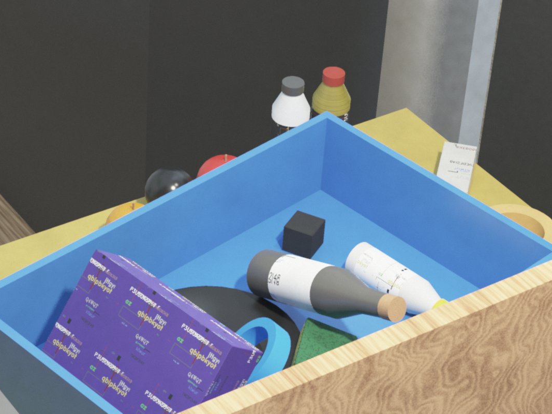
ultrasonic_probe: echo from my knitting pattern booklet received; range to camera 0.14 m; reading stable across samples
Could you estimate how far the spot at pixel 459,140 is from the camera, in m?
3.61

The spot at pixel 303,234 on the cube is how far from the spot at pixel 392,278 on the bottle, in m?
0.14

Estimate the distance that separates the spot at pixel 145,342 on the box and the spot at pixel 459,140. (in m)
1.65

